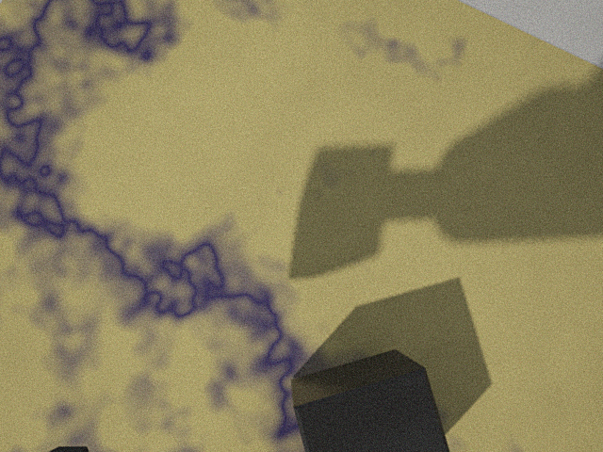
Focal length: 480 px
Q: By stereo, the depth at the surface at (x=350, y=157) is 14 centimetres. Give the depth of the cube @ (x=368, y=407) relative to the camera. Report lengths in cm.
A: 10.3 centimetres
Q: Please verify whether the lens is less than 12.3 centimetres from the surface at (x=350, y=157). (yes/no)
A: no
